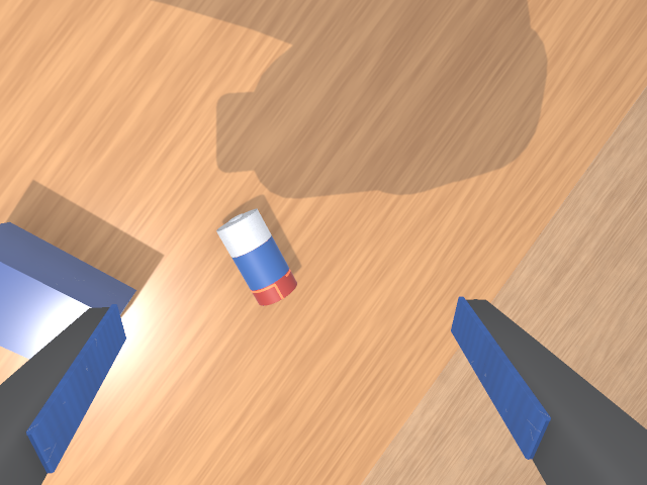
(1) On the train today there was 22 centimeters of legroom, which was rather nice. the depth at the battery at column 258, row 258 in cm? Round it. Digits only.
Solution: 20
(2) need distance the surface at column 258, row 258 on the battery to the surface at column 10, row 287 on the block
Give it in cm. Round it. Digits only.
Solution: 11
